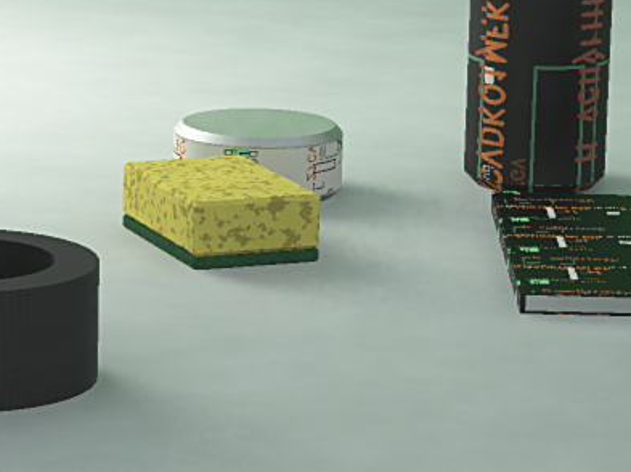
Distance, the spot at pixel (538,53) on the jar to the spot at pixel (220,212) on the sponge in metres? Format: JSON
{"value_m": 0.24}
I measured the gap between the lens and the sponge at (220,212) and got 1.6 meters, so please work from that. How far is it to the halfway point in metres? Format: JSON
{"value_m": 0.8}
